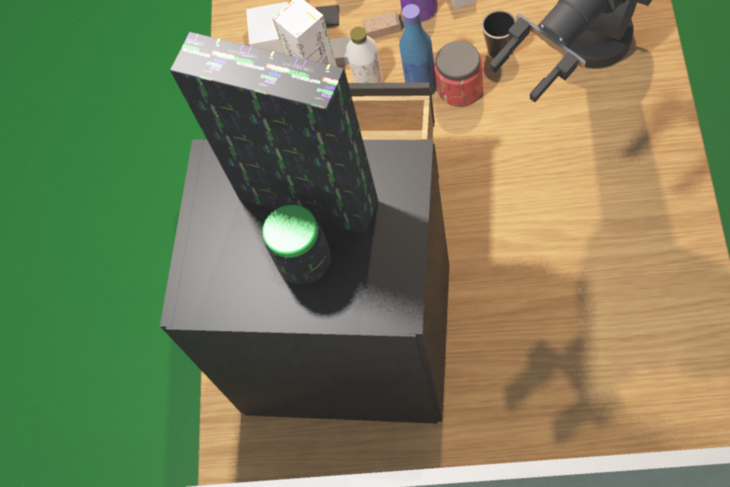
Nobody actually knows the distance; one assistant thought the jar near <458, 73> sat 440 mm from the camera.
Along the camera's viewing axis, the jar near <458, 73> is 1771 mm out.
